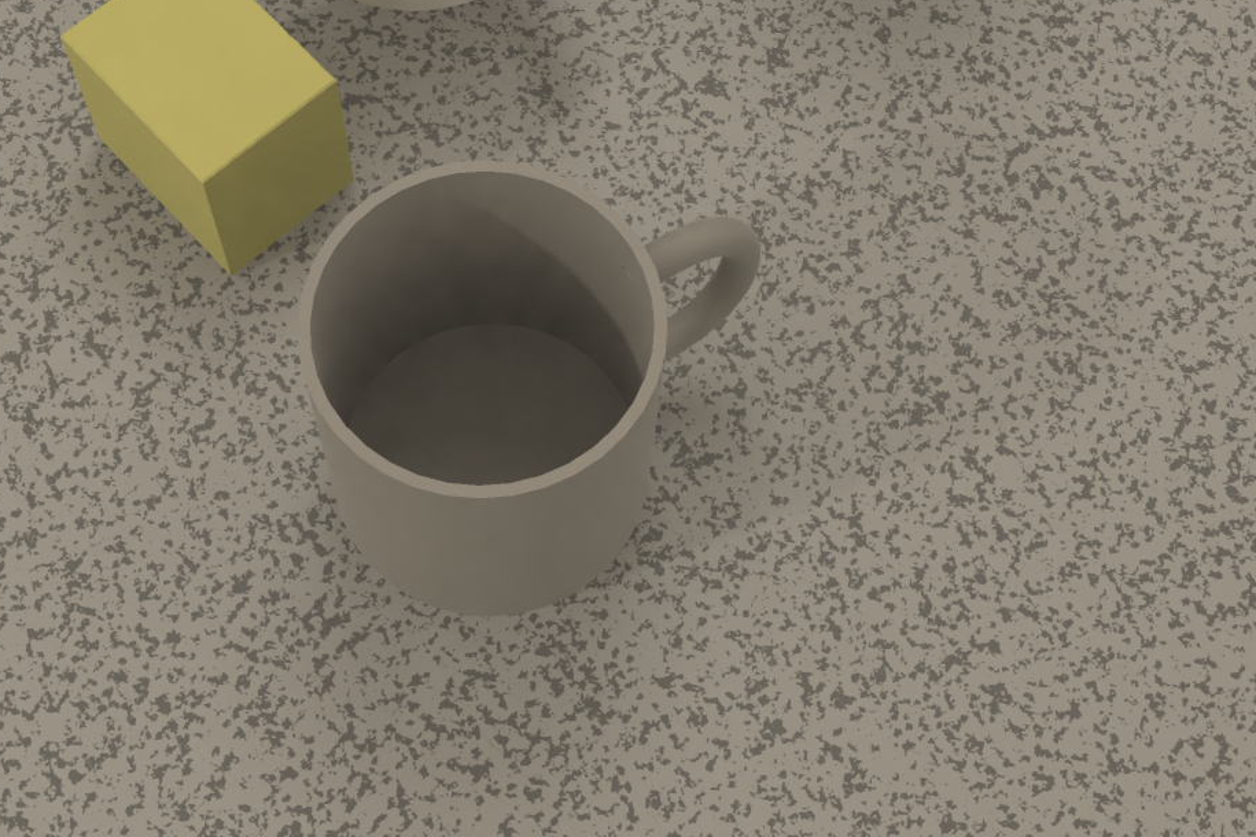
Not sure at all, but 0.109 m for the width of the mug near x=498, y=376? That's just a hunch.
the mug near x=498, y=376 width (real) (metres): 0.092
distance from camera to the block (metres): 0.555
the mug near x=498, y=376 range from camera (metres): 0.581
